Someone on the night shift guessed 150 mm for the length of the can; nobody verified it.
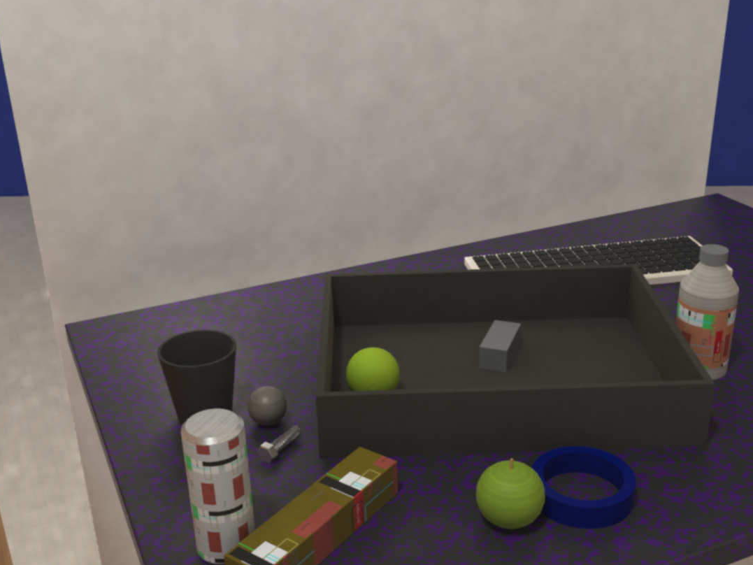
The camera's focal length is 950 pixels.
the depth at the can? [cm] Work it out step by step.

True size ≈ 12.8 cm
Edge pixels: (210, 409), (225, 553)
Size in pixels = sqrt((225 - 210)^2 + (553 - 409)^2) = 145 px
Depth = focal length * true size / size in pixels = 950 * 12.8 / 145 = 83.9 cm
